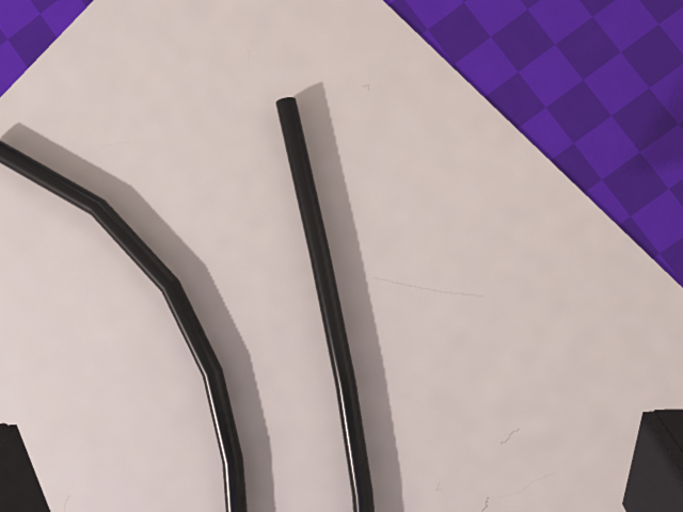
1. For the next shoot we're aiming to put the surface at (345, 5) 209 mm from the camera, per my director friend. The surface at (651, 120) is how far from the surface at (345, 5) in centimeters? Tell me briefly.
roughly 10.8 centimeters
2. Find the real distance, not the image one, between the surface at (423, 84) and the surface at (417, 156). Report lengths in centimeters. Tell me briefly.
The distance is about 2.4 centimeters.
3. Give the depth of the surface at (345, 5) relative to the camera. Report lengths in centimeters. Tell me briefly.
Maybe 18.8 centimeters.
